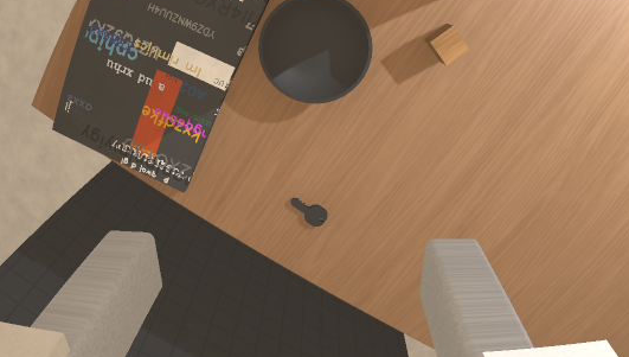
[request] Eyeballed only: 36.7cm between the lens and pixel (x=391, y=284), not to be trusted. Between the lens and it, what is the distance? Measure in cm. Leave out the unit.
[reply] 47.2
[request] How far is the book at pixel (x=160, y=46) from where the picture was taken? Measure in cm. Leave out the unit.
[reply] 37.1
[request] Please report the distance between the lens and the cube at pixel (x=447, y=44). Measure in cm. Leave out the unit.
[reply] 35.6
